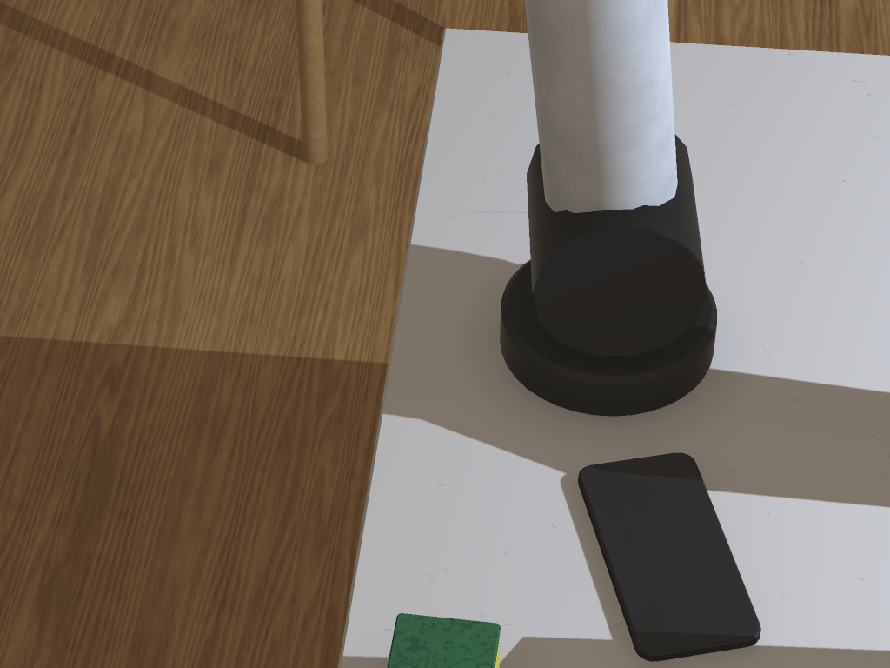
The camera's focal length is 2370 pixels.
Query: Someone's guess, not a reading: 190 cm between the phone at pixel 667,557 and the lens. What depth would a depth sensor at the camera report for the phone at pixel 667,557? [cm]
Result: 139 cm, roughly.
